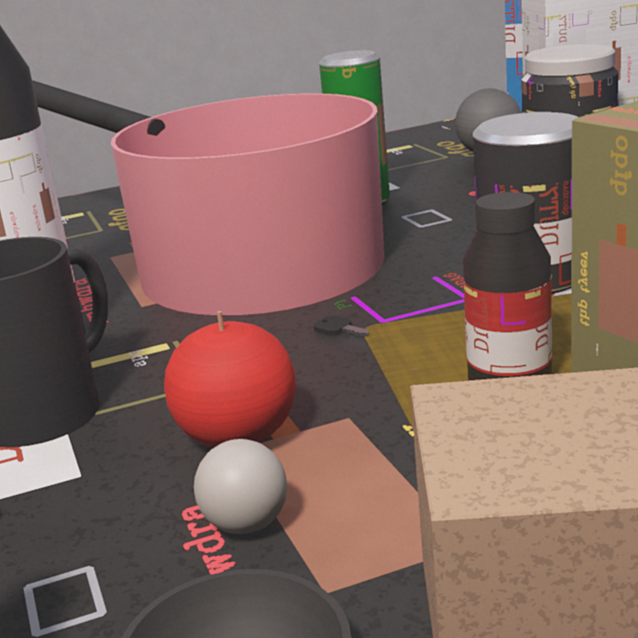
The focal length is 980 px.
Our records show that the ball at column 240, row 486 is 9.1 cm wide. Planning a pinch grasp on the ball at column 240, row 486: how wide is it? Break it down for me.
True span = 9.1 cm (from the question)
There's nothing to calculate: the width is 9.1 cm.
